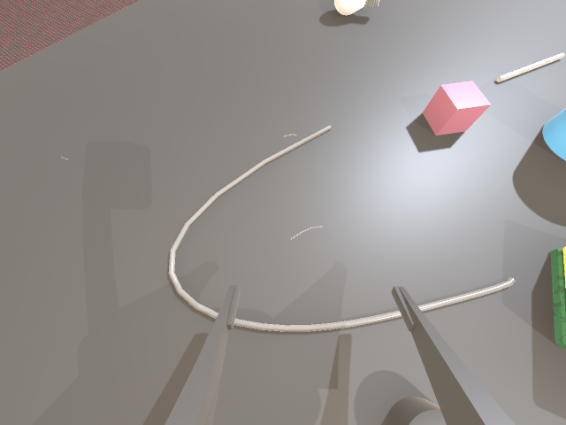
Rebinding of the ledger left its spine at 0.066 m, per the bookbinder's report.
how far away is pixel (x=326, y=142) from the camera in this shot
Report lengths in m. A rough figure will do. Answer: 0.18
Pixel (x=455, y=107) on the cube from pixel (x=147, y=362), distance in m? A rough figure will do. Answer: 0.25
